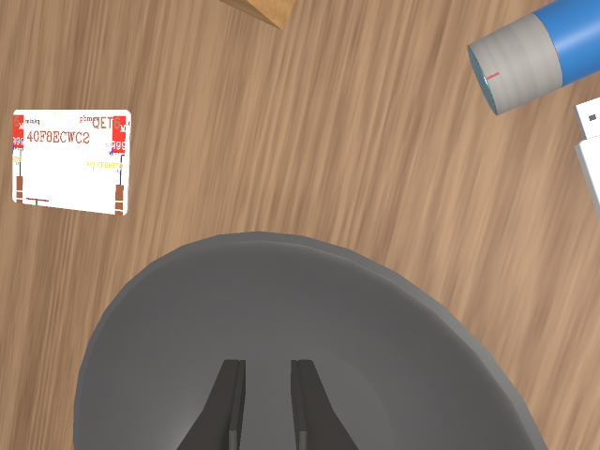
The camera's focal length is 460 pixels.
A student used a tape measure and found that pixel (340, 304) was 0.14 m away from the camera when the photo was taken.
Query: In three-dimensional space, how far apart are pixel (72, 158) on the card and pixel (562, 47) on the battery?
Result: I get 0.172 m.
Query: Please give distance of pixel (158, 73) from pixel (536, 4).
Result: I get 0.123 m.
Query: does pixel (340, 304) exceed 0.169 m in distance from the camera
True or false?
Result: false
